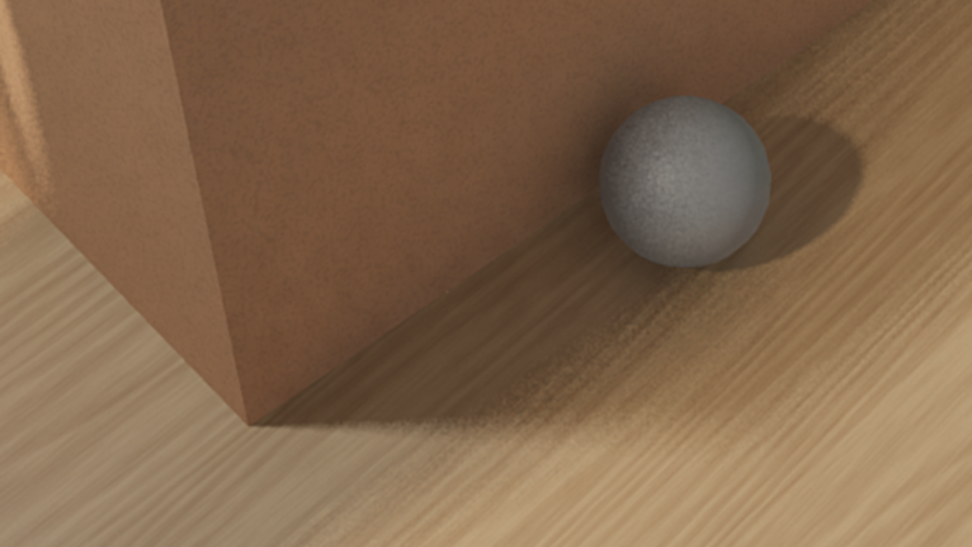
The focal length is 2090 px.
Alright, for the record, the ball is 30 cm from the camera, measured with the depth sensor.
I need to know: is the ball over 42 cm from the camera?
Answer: no
